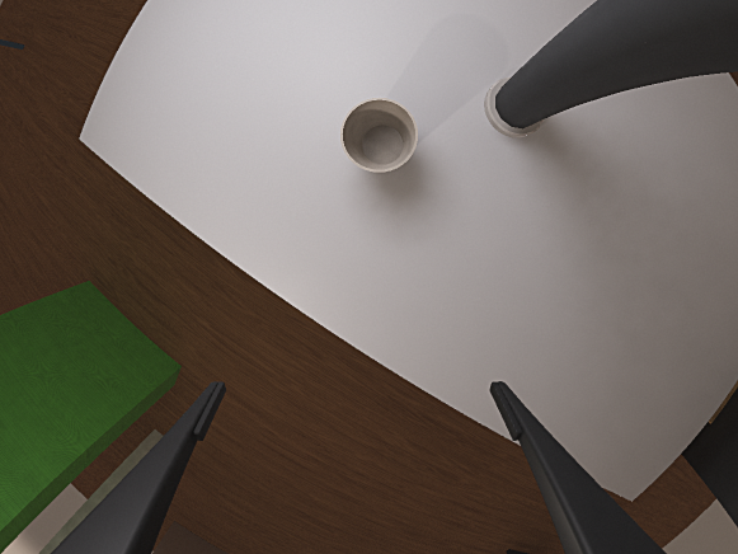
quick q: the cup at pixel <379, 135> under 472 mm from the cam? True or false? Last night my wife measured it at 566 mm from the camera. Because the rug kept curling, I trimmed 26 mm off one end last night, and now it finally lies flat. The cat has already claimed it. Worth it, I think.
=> false
